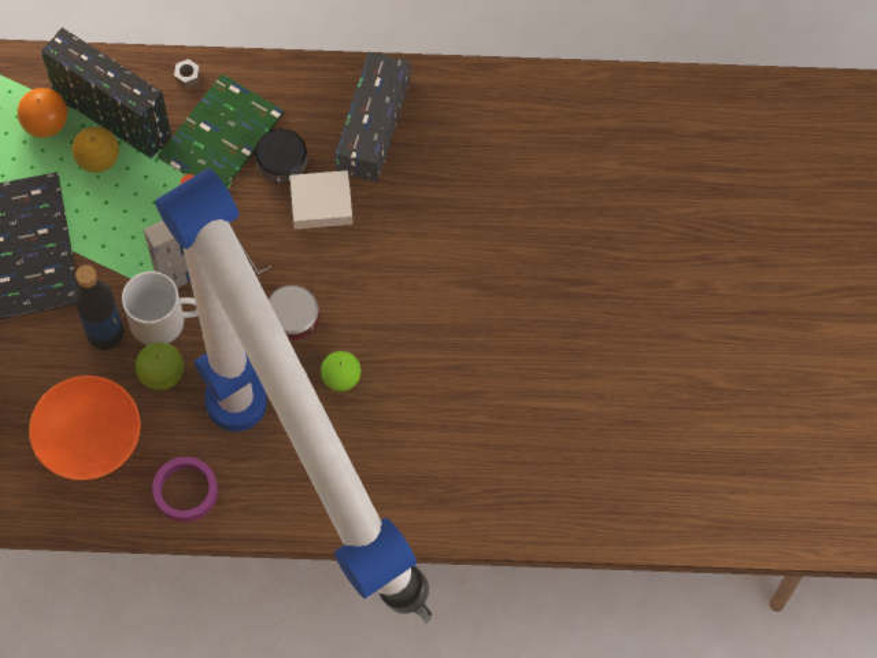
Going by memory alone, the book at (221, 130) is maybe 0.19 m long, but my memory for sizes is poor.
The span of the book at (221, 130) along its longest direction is 0.18 m.
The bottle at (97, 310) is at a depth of 3.32 m.
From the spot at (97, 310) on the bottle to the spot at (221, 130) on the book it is 0.44 m.
